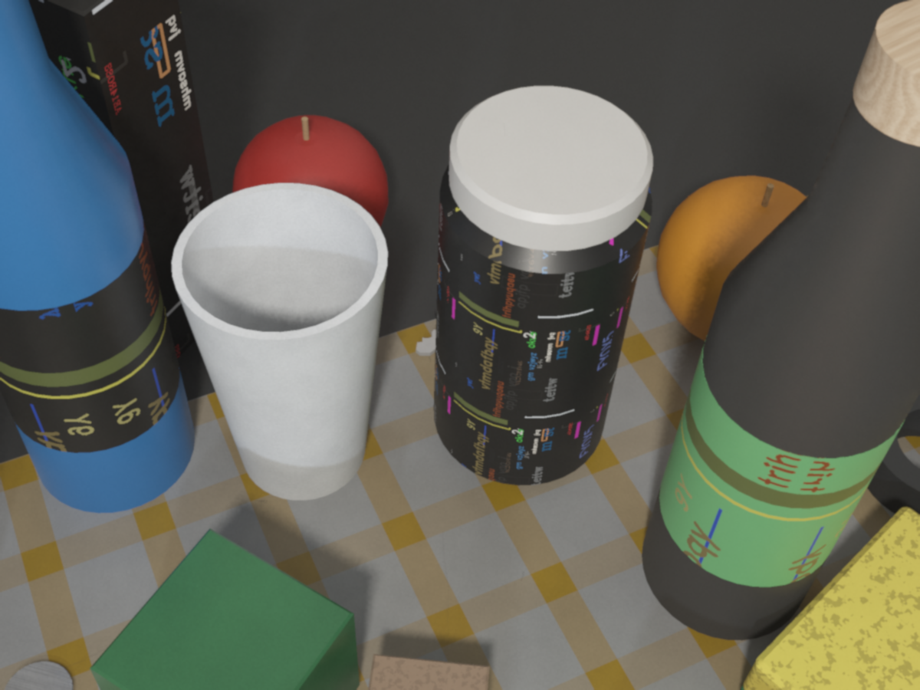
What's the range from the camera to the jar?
It's roughly 35.5 centimetres from the lens.
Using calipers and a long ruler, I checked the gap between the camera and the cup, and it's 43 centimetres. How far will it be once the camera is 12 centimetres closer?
That comes to 31 centimetres.
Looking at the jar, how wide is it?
6.5 centimetres
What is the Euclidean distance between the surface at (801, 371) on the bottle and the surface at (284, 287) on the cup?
Straight line: 19.7 centimetres.
